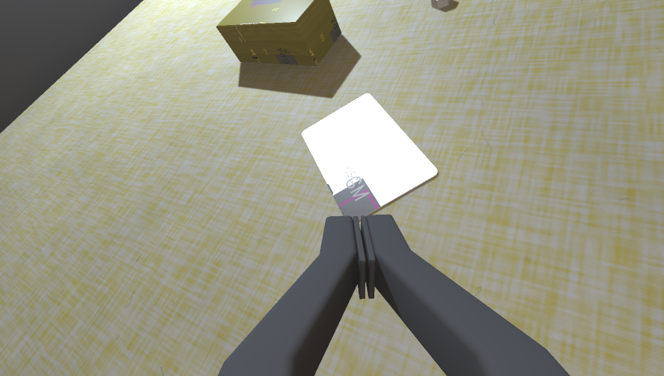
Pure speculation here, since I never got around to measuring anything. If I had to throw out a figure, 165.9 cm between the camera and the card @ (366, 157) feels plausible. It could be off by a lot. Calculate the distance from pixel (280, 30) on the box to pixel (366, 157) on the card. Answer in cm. The 3D distance between pixel (280, 30) on the box and pixel (366, 157) on the card comes to 13.5 cm.
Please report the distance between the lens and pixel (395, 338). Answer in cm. Pixel (395, 338) is at a depth of 13 cm.
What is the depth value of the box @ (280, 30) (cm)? The distance between the lens and the box @ (280, 30) is 24.9 cm.
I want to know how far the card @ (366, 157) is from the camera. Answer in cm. The camera is separated from the card @ (366, 157) by 18.8 cm.
